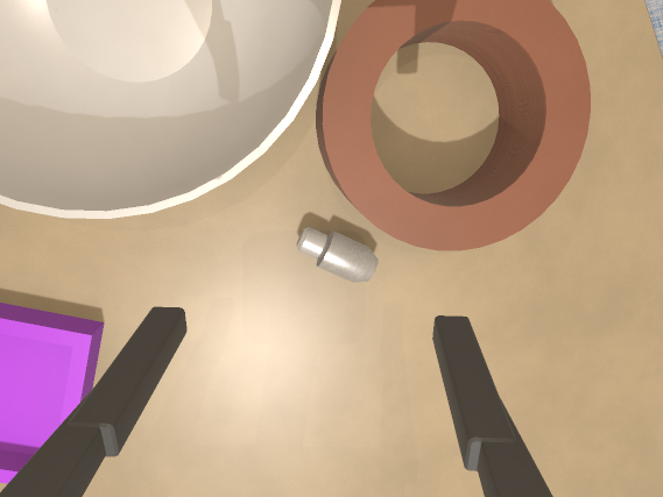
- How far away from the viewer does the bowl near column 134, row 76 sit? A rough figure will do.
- 23 cm
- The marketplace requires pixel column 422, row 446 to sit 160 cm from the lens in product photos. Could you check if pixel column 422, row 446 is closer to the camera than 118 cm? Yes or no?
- Yes
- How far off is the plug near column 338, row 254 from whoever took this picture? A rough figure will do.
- 24 cm
